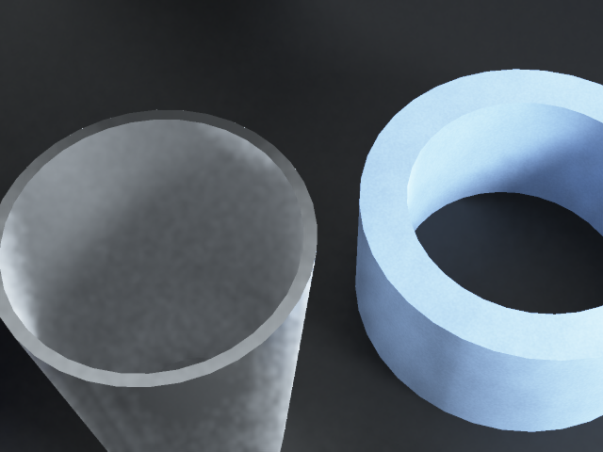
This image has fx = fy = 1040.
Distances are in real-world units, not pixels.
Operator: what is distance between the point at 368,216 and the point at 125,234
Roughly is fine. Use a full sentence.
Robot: The straight-line distance between the point at 368,216 and the point at 125,234 is 3 inches.
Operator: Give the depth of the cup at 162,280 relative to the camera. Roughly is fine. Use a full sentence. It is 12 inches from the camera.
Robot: Relative to the camera, the cup at 162,280 sits at a depth of 12 inches.
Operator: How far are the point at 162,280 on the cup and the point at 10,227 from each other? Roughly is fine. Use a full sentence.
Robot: Taking depth into account, the point at 162,280 on the cup and the point at 10,227 are 3 inches apart.
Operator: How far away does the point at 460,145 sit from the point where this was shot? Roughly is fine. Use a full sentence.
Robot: The depth at the point at 460,145 is 14 inches.
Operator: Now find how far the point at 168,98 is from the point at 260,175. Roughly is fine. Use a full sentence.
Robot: The vector from the point at 260,175 to the point at 168,98 has a length of 6 inches.
